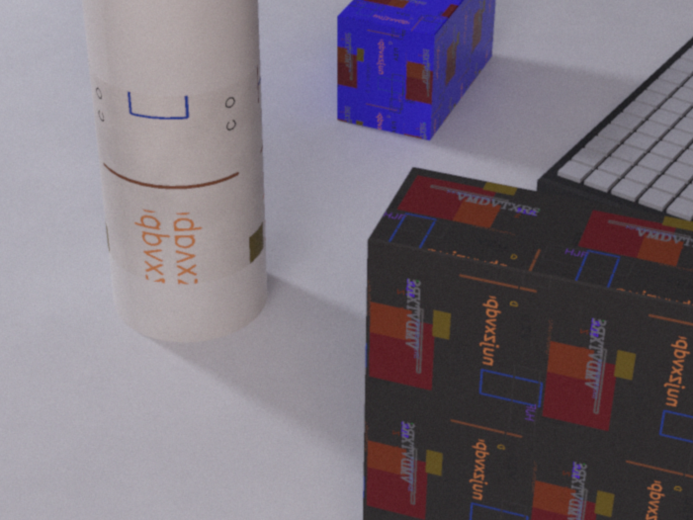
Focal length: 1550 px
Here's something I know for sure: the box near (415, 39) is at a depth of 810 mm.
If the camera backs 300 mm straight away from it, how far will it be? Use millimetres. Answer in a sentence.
That would be 1110 mm.
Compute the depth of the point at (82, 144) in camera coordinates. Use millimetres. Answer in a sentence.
The point at (82, 144) sits 835 mm from the camera.
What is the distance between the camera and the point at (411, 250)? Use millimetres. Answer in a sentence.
The point at (411, 250) has a depth from the camera of 465 mm.
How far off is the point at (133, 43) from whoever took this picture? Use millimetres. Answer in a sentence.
The camera sees the point at (133, 43) at a depth of 612 mm.
